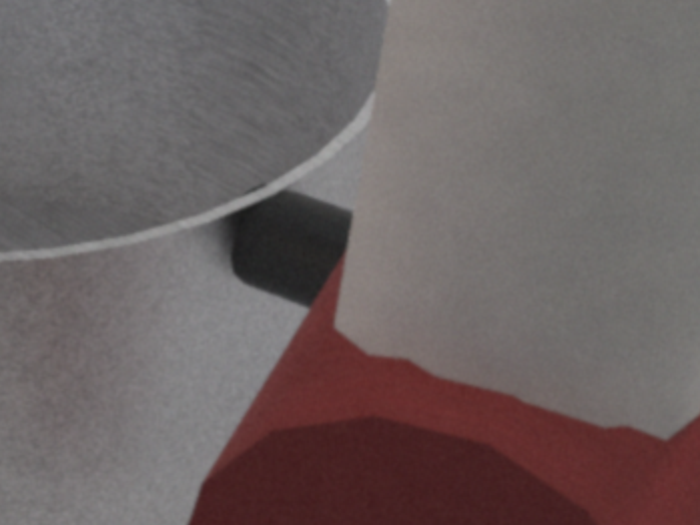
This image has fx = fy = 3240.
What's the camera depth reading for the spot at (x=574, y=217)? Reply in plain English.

The range from the camera to the spot at (x=574, y=217) is 463 millimeters.

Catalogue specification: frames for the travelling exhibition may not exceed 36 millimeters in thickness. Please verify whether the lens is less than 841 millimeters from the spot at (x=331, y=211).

Yes

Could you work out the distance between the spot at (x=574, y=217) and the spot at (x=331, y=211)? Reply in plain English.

As the crow flies, the spot at (x=574, y=217) to the spot at (x=331, y=211) is 205 millimeters.

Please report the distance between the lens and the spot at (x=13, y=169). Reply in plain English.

The spot at (x=13, y=169) sits 865 millimeters from the camera.

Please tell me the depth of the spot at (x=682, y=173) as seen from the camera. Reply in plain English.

The spot at (x=682, y=173) has a depth from the camera of 462 millimeters.

